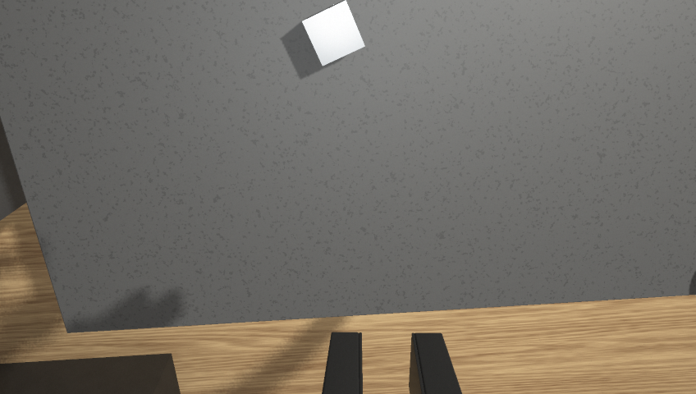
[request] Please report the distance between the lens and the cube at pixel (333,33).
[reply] 35 cm
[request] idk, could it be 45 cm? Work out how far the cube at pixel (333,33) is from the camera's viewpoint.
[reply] 35 cm
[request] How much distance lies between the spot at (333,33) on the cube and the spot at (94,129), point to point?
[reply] 20.3 cm
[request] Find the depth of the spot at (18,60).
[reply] 38.3 cm
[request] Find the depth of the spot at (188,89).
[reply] 39.3 cm
